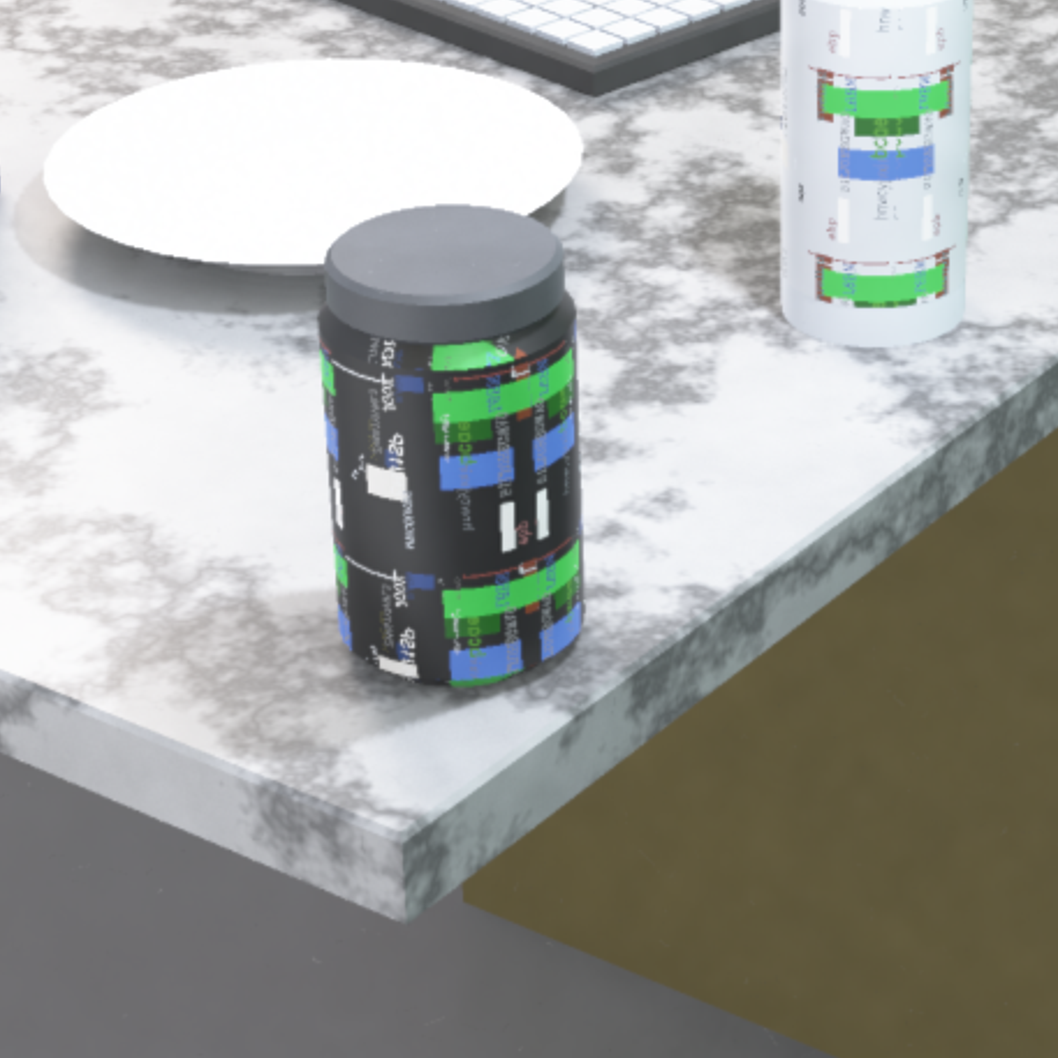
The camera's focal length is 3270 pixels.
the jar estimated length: 13.6 centimetres
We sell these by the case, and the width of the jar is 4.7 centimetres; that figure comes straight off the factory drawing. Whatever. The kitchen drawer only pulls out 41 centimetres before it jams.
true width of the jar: 4.7 centimetres
